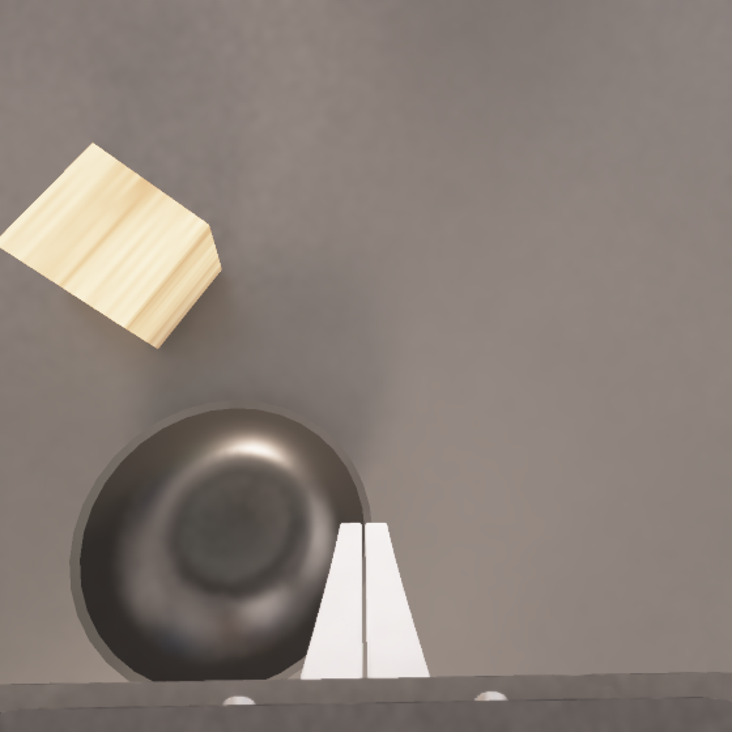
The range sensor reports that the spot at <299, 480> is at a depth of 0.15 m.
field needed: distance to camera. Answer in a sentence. Relative to the camera, the spot at <299, 480> sits at a depth of 0.15 m.
